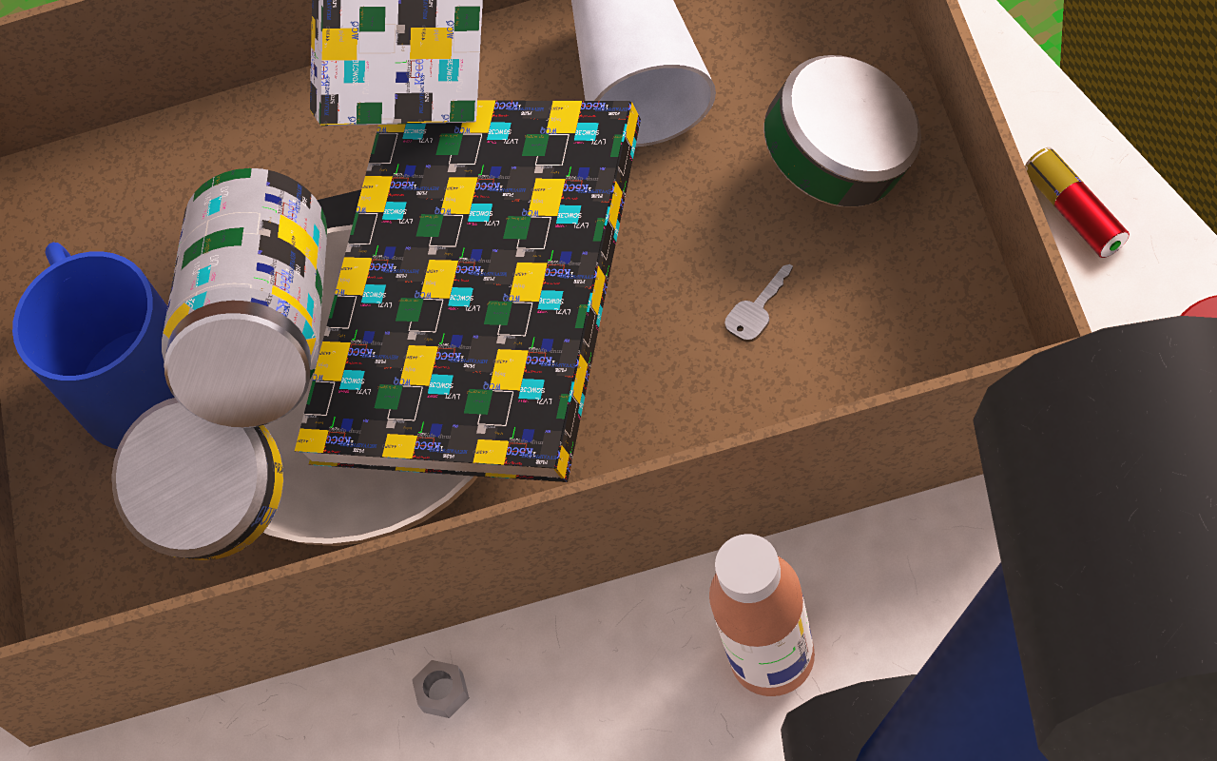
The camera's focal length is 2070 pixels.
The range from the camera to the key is 117.8 centimeters.
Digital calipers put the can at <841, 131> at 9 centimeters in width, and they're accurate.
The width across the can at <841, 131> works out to 9 centimeters.
